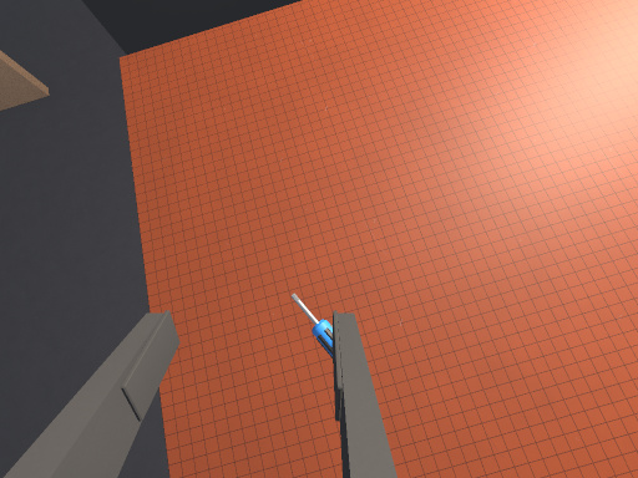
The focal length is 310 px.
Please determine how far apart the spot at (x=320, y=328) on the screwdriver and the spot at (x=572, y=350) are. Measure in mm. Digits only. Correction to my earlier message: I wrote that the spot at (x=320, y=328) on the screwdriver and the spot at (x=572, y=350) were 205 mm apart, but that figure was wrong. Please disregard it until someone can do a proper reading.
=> 249
